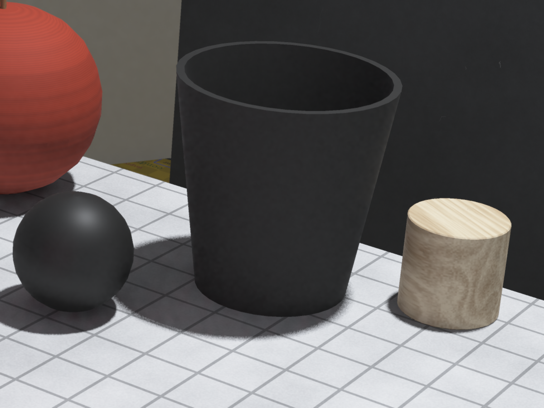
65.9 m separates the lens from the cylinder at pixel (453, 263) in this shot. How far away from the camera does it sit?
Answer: Roughly 65.9 centimetres. The 65.9 m figure must have the wrong number or unit.
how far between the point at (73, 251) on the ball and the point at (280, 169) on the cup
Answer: 7.7 centimetres
